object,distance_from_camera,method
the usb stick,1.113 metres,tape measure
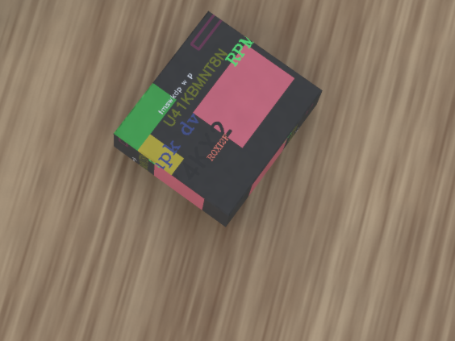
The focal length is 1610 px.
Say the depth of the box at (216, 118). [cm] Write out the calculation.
Real span: about 7.2 cm
Opposite edges: (159, 74), (274, 160)
Span in pixels = sqrt((274 - 159)^2 + (160 - 74)^2) = 144 px
Depth = focal length * real span / span in pixels = 1610 * 7.2 / 144 = 80.5 cm
